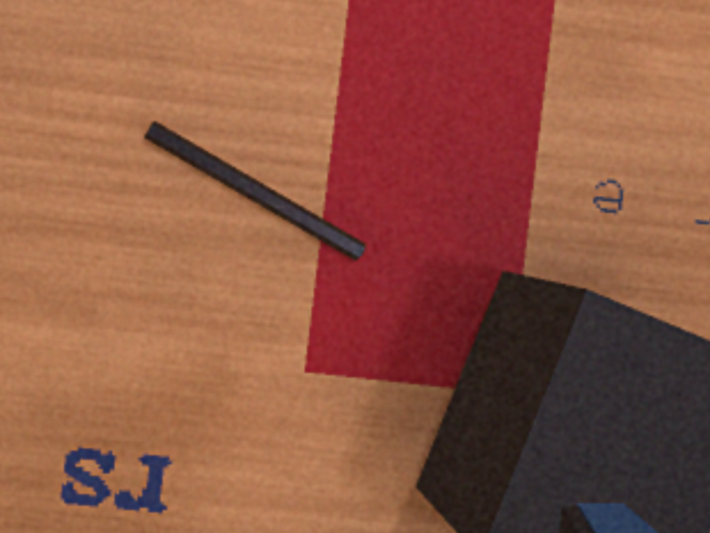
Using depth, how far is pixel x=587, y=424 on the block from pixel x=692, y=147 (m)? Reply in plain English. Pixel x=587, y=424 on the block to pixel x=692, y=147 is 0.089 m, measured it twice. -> The segment joining pixel x=587, y=424 on the block and pixel x=692, y=147 has a length of 0.089 m.
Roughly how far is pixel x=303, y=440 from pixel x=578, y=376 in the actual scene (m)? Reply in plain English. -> The 3D distance between pixel x=303, y=440 and pixel x=578, y=376 comes to 0.072 m.
